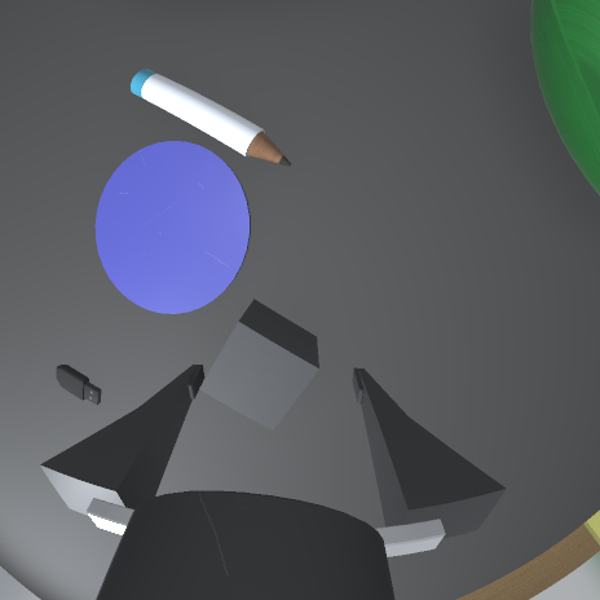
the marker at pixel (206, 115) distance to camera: 12.2cm
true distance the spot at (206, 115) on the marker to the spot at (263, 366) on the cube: 11.5cm
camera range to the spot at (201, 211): 14.4cm
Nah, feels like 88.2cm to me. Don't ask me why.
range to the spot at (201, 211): 14.4cm
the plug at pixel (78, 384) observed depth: 16.7cm
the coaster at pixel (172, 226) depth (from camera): 14.6cm
